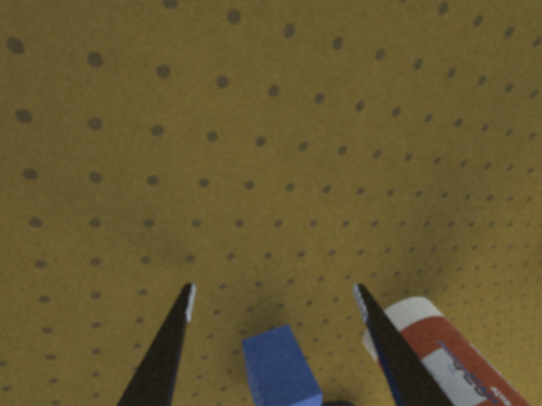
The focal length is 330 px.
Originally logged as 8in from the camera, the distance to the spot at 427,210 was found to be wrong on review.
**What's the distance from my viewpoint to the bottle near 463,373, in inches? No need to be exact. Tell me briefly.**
7in or so.

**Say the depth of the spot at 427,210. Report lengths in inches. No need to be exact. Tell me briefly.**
It's about 7in away.

